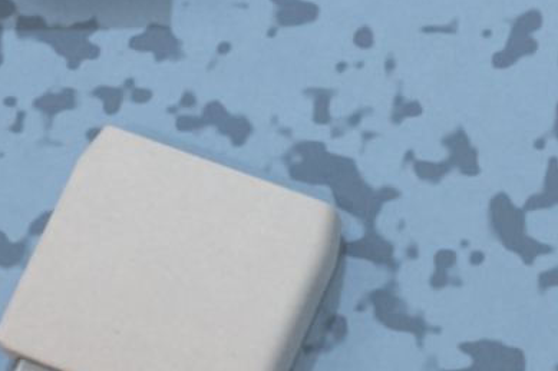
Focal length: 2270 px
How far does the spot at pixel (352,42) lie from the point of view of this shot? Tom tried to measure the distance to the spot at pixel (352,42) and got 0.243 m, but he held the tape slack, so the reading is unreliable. Approximately 0.339 m.
